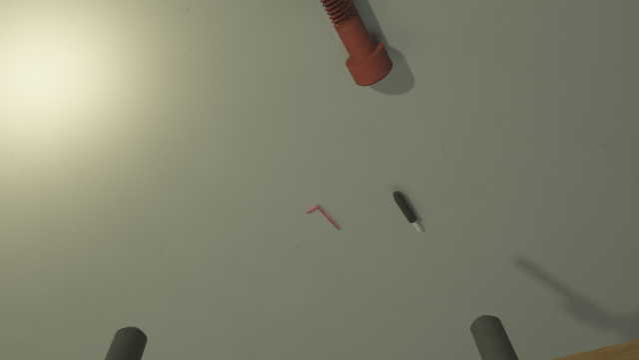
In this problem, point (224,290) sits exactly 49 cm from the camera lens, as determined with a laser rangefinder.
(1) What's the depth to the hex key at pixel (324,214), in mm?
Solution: about 424 mm
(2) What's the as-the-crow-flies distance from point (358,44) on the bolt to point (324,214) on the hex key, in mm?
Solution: about 178 mm
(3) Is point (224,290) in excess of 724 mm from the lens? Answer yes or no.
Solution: no
